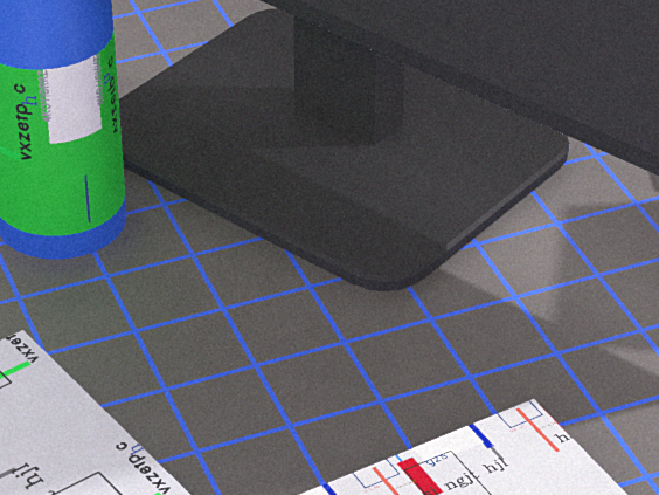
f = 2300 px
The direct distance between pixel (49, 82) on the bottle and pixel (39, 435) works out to 184 millimetres.
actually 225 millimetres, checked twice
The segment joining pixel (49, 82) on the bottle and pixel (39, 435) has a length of 225 millimetres.
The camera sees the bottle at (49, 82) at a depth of 1339 millimetres.
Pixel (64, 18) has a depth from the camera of 1320 millimetres.
